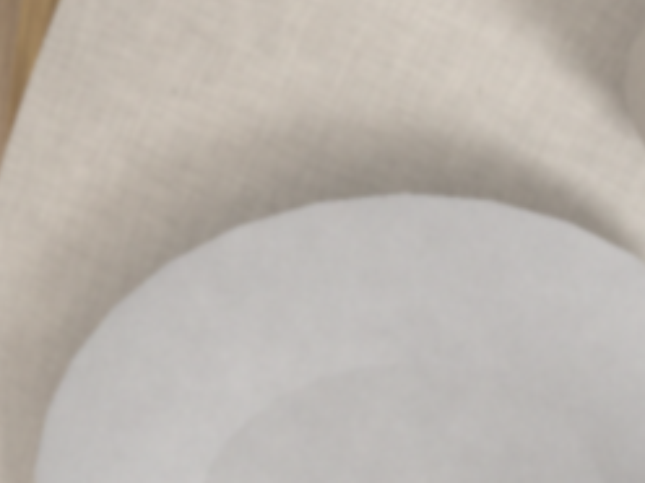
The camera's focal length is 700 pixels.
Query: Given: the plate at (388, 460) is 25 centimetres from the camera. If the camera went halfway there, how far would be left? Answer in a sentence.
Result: It works out to 12.5 centimetres.
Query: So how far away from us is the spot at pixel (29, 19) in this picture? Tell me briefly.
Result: 22.3 centimetres from the camera.
